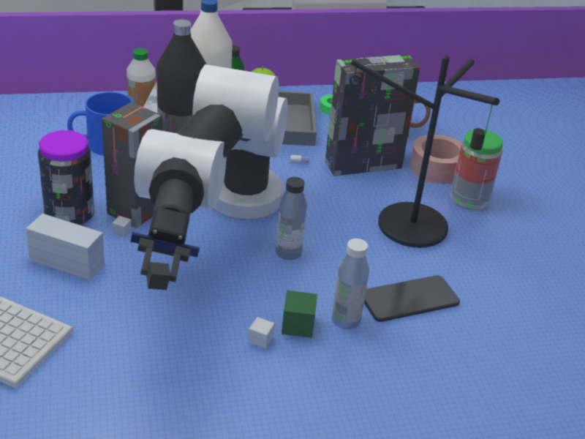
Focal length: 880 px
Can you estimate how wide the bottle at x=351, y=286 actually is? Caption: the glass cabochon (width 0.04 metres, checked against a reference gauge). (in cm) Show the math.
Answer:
Distance ≈ 133.0 cm
Endpoints: (336, 281), (366, 286)
Size in the image = √((366 − 336)² + (286 − 281)²) = 30 px
True size = distance × size in the image ÷ focal length = 133.0 × 30 ÷ 880 = 4.5 cm
